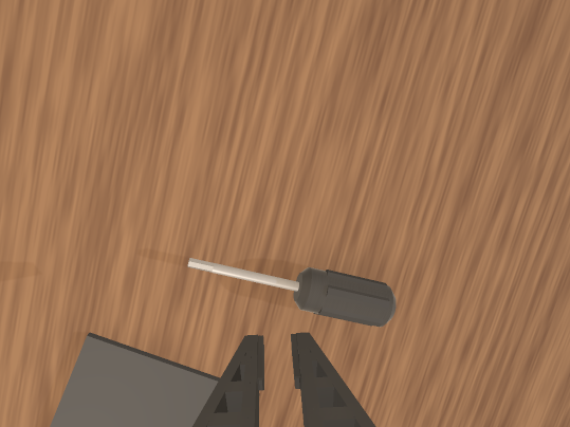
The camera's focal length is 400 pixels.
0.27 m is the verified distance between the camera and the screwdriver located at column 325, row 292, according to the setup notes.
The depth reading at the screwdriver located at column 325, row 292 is 0.27 m.
